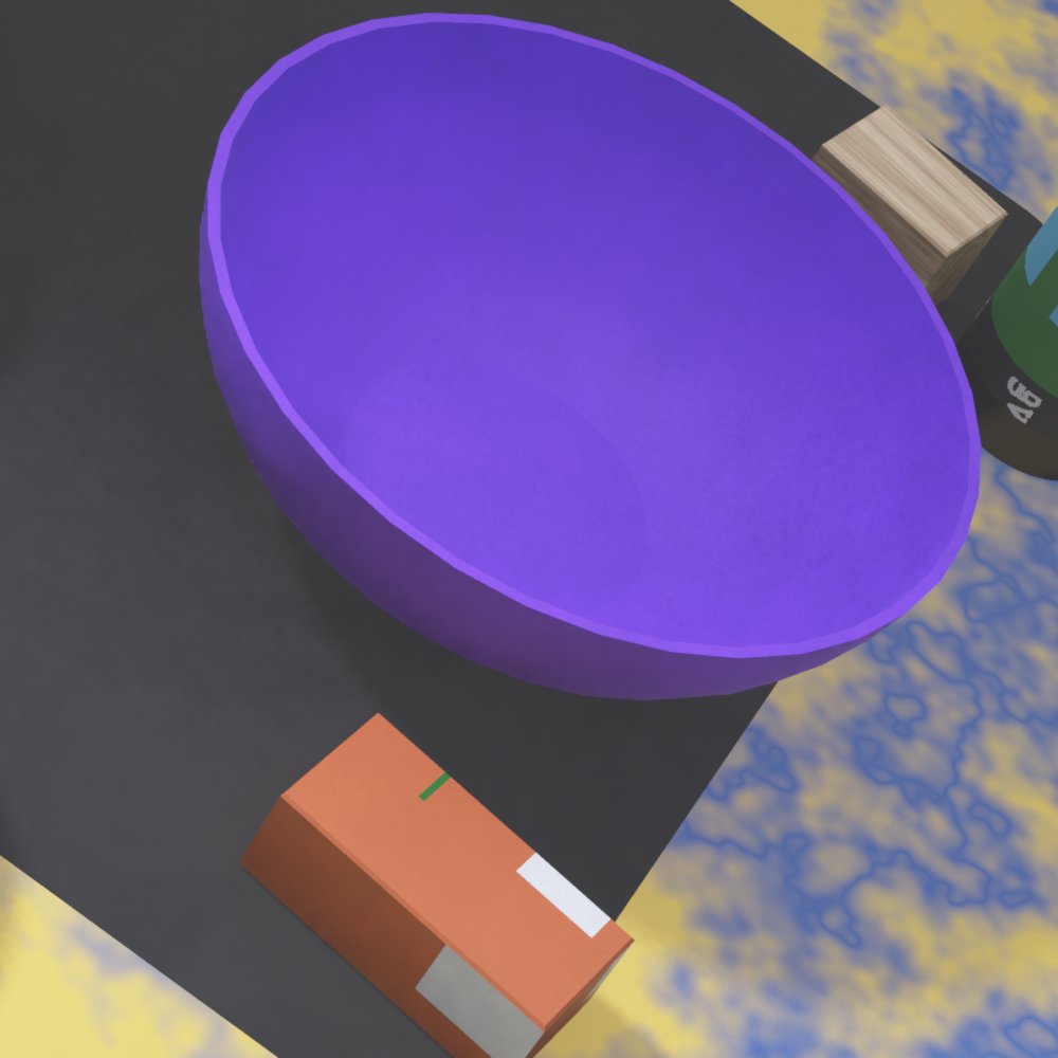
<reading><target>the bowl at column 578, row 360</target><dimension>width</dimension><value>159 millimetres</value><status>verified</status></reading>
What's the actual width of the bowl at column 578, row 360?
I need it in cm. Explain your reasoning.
Real size ≈ 15.9 cm (from the question)
Answer: 15.9 cm
